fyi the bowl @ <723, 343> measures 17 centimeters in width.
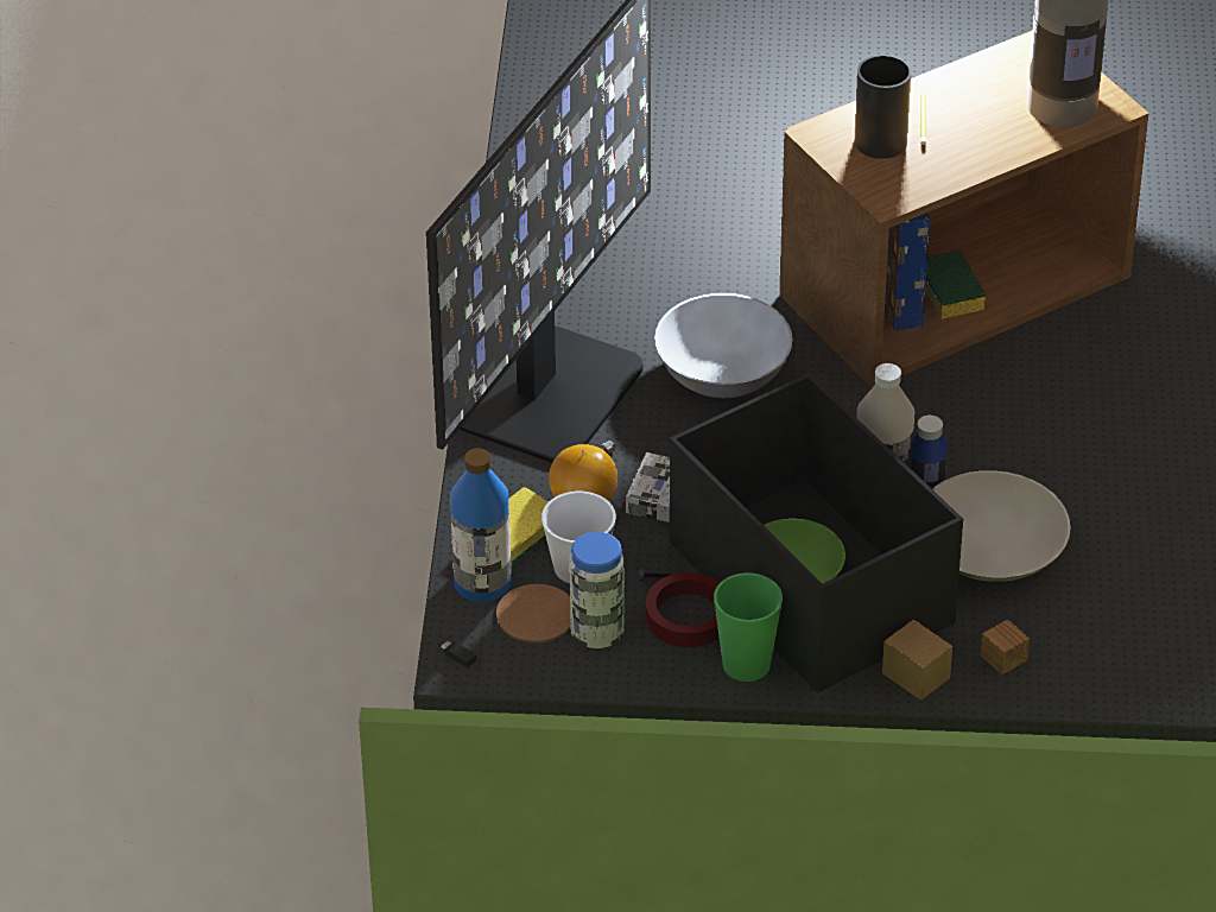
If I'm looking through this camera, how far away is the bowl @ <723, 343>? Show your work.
True size ~ 17.0 cm (from the question)
Edges: (656, 345), (791, 345)
Size in the image = 791 - 656 = 135 px
Focal length ~ 3890 px
Distance = focal length * true size / size in the image = 3890 * 17.0 / 135 = 489.9 cm
